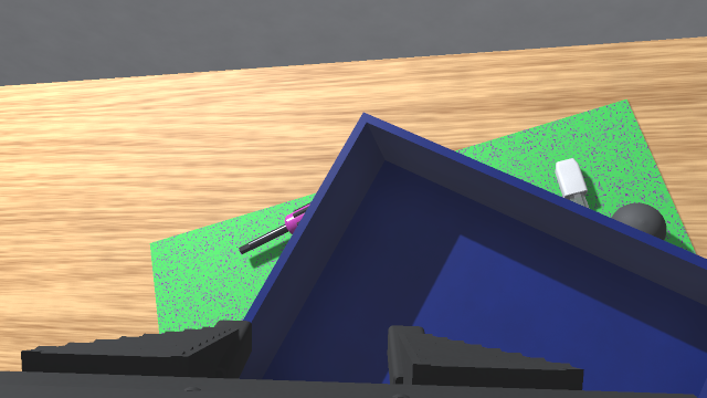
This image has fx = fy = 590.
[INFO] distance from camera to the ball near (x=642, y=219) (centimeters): 43.1
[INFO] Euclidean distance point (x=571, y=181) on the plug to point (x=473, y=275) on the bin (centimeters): 10.9
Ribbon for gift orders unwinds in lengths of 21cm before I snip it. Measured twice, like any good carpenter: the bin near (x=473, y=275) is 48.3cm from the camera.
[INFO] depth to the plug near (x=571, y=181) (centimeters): 47.7
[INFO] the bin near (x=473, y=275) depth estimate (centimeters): 48.3
